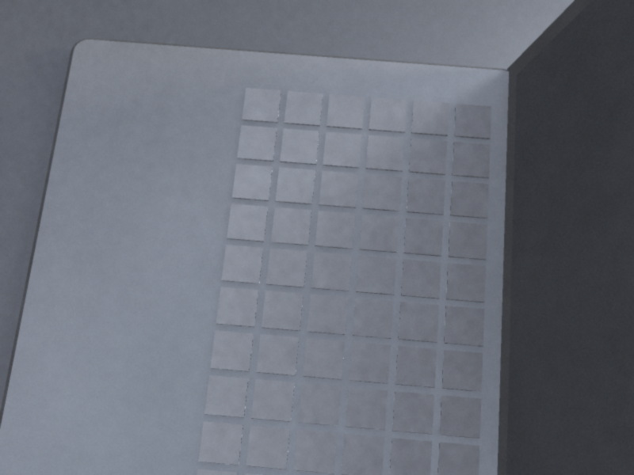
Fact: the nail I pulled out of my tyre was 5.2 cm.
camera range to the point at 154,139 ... 46.5 cm
